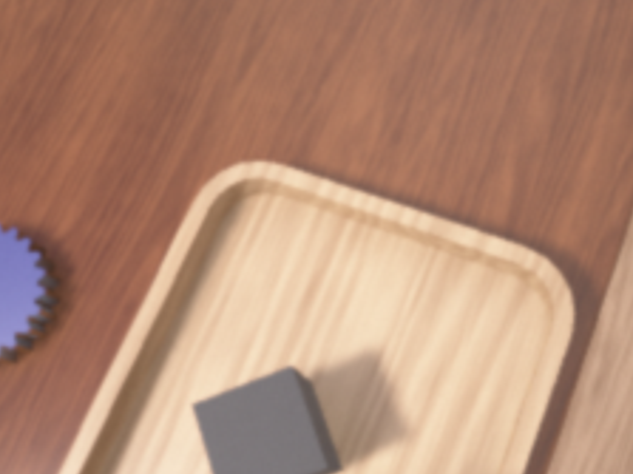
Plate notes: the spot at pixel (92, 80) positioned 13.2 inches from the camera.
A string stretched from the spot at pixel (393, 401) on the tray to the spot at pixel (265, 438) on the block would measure 2.3 inches.
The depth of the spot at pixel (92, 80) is 13.2 inches.
